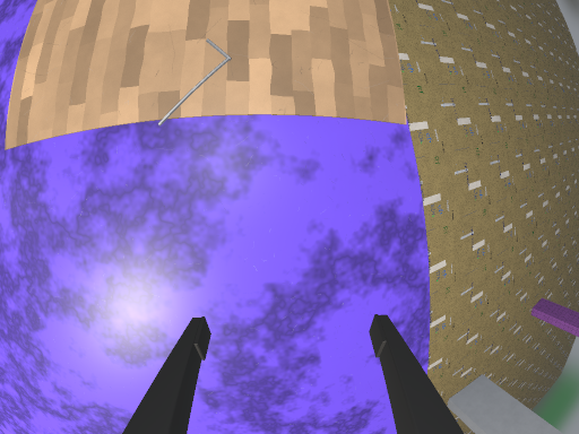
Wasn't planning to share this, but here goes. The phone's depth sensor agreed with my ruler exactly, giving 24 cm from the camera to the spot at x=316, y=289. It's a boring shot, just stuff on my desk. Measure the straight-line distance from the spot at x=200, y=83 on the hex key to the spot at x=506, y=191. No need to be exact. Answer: 157 cm.
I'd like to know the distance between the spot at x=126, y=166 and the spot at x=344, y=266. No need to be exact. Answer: 22 cm.
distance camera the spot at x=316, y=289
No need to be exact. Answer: 24 cm.
